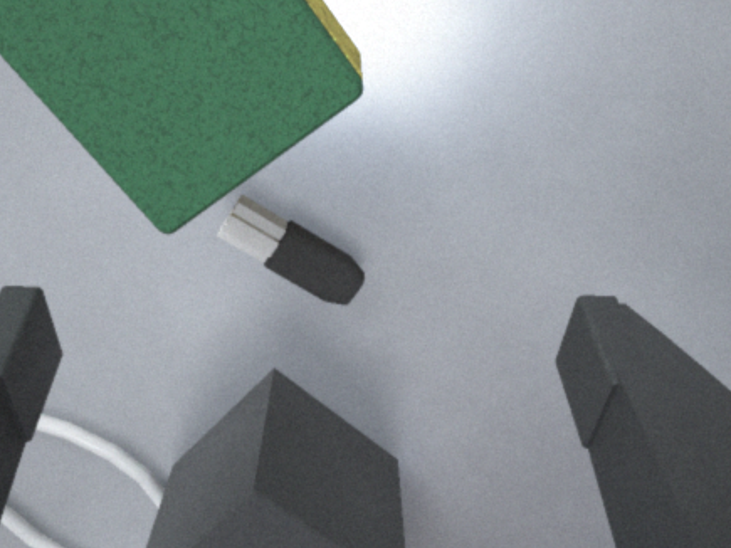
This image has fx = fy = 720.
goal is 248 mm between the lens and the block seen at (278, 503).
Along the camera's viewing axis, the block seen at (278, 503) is 179 mm out.
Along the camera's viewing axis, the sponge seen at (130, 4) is 136 mm out.
